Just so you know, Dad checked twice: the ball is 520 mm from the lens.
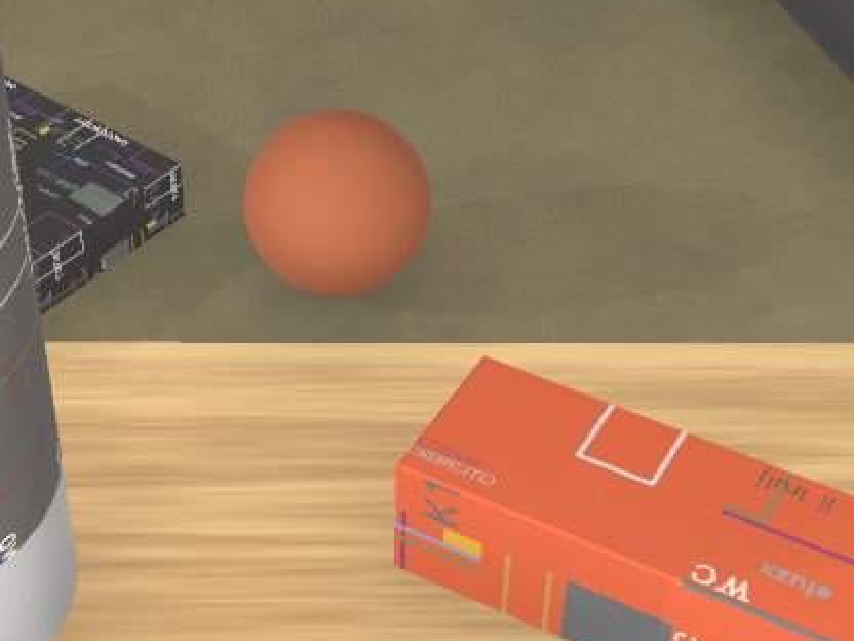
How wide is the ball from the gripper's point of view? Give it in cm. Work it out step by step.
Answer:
Distance = 52.0 cm (from the question)
Endpoints: (245, 203), (430, 203)
Size in pixels = 430 - 245 = 185 px
Focal length: about 1800 px
True size = distance * size in pixels / focal length = 52.0 * 185 / 1800 = 5.3 cm
